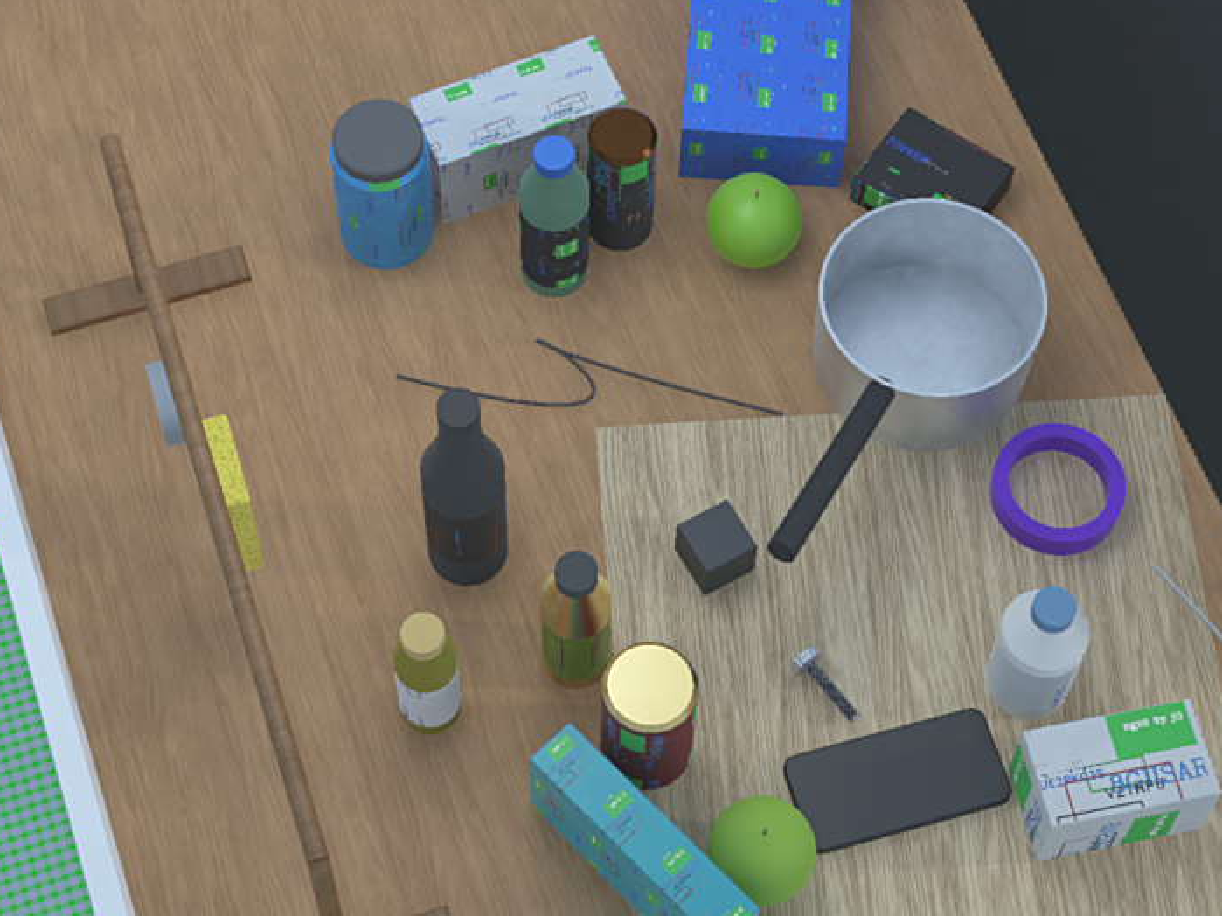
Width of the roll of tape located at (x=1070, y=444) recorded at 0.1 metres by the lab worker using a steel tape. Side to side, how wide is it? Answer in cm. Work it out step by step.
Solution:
Physical span = 10.0 cm (given)
No estimate is needed, so the answer is 10.0 cm.
